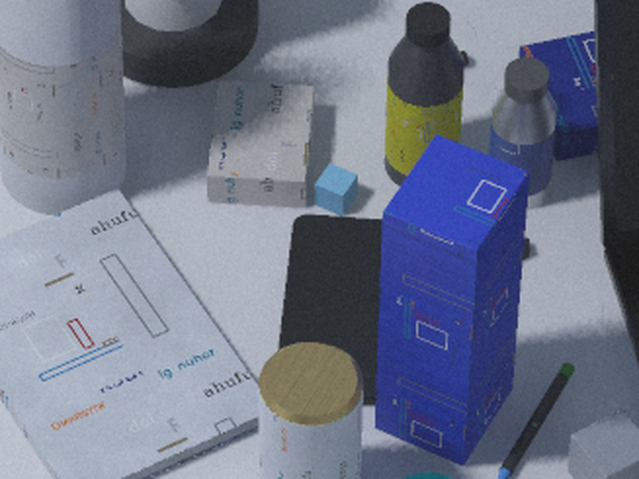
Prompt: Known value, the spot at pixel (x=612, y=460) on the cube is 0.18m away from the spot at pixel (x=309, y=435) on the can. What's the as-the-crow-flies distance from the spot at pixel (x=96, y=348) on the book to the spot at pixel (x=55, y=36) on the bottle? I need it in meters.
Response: Around 0.18m.

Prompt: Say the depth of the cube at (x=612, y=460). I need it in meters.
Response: Around 2.25m.

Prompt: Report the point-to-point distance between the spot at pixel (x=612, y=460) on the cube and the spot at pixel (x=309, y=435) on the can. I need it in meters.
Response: 0.18m.

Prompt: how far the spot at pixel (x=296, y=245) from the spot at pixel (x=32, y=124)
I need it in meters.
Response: Around 0.17m.

